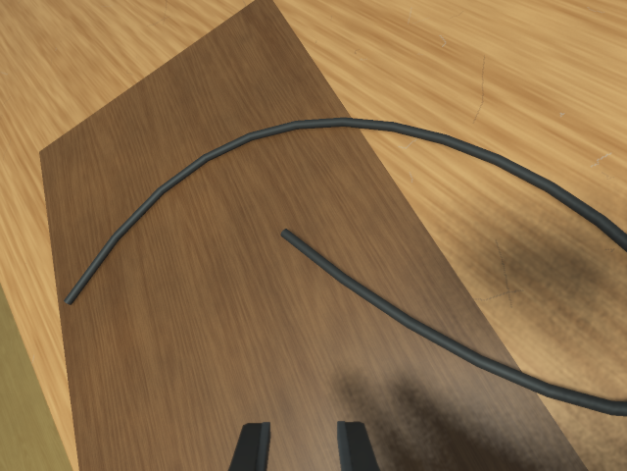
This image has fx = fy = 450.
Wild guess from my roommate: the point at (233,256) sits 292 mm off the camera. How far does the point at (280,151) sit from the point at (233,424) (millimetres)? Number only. 140
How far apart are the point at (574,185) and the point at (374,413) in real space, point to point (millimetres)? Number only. 124
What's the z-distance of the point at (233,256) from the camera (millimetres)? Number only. 234
